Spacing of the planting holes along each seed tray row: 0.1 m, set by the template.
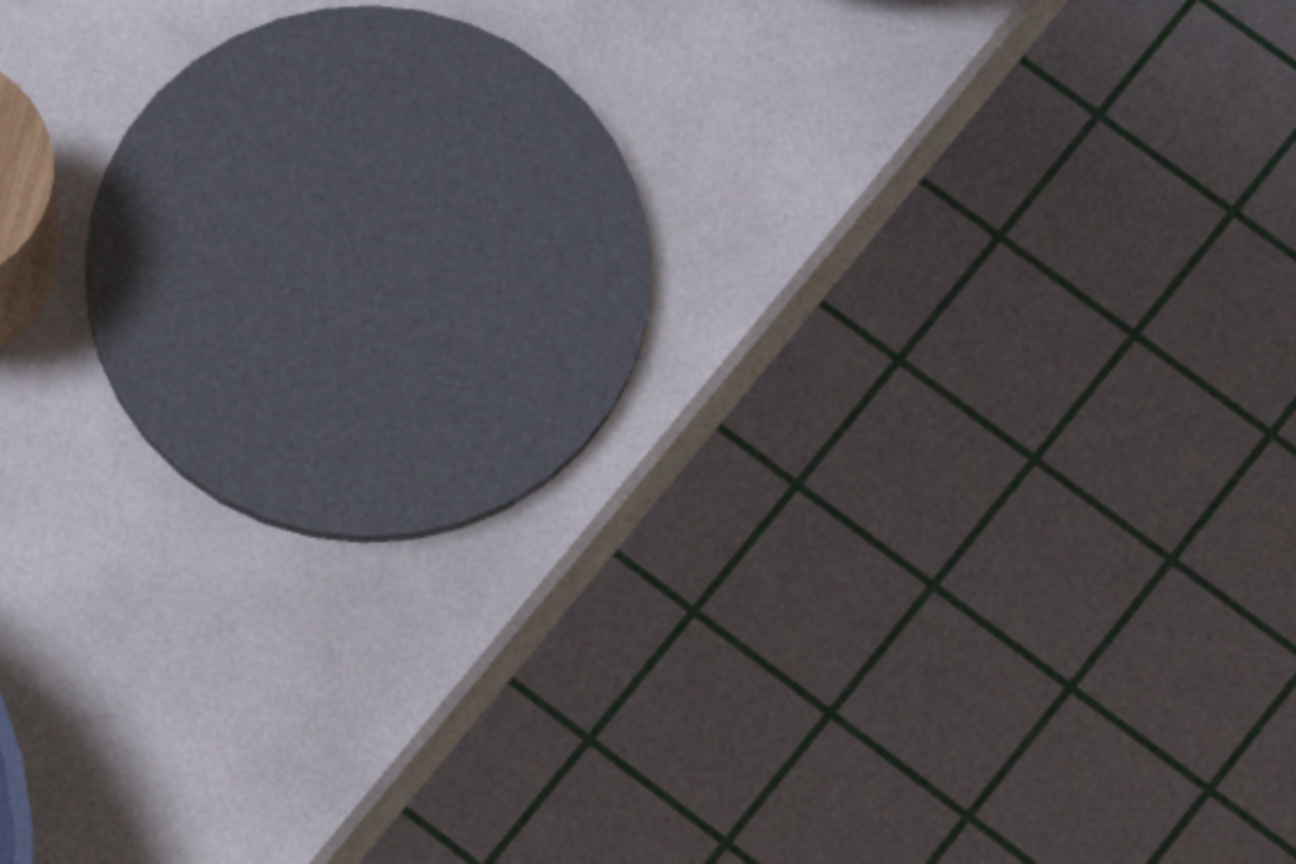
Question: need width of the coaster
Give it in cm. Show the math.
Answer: Distance from the camera ≈ 126.3 cm
Opposite edges: (86, 273), (651, 273)
Span in pixels = 651 - 86 = 565 px
Focal length ≈ 7180 px
Real span = distance from the camera × span in pixels / focal length = 126.3 × 565 / 7180 = 9.9 cm
